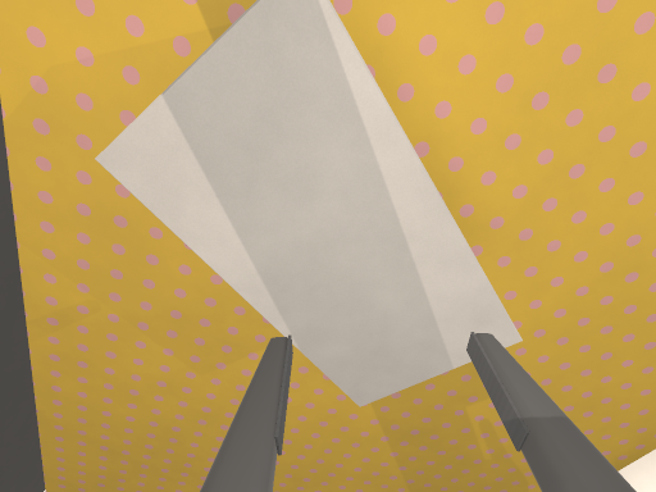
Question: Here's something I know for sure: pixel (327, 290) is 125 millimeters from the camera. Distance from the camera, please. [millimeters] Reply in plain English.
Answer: Relative to the camera, pixel (327, 290) sits at a depth of 125 millimeters.

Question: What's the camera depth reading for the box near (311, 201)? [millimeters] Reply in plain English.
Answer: The camera sees the box near (311, 201) at a depth of 106 millimeters.

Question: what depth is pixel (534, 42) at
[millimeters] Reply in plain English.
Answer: The distance between the lens and pixel (534, 42) is 144 millimeters.

